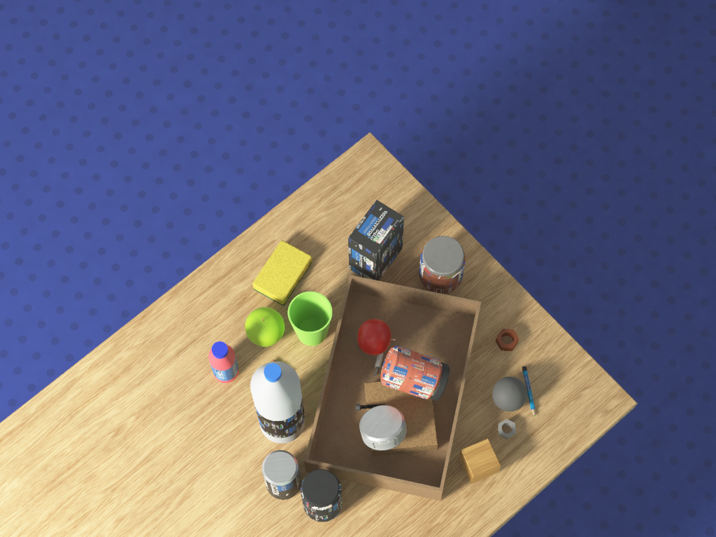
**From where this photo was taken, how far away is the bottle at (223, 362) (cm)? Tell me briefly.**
I'd estimate 271 cm.

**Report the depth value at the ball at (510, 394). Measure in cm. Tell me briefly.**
I'd say 273 cm.

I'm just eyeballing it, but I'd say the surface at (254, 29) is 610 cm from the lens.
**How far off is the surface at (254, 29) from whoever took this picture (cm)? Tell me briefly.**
397 cm.

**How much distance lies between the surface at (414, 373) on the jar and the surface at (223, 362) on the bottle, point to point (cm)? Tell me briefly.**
Just about 36 cm.

